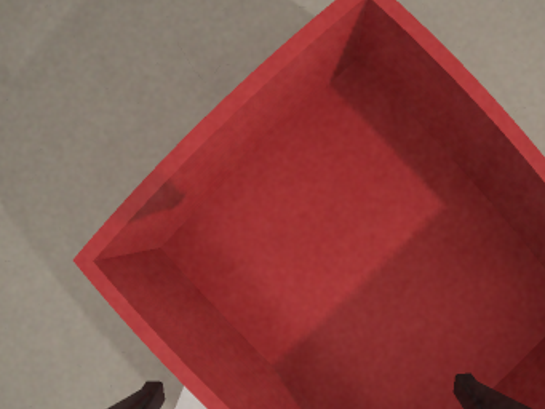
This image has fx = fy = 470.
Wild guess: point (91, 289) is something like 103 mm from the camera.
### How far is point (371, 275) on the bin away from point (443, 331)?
56 mm

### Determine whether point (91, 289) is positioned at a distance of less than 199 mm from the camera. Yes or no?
no

